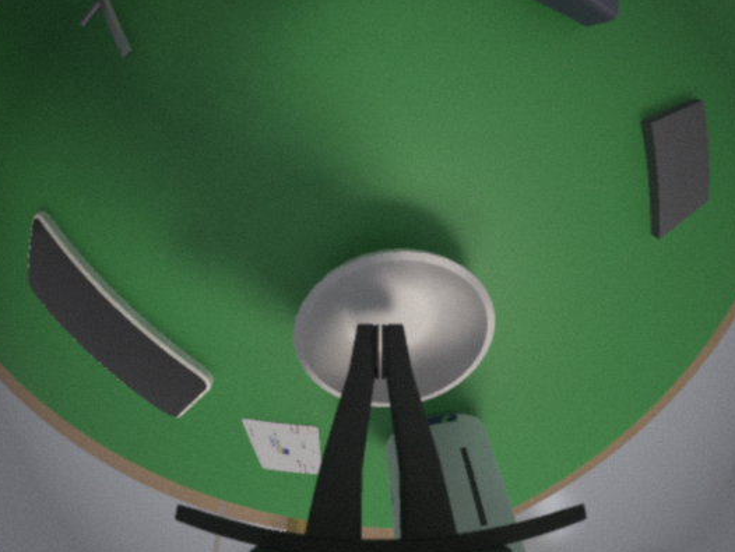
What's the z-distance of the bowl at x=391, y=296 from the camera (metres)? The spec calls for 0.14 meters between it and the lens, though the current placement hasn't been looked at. 0.13
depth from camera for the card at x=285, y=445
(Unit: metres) 0.19
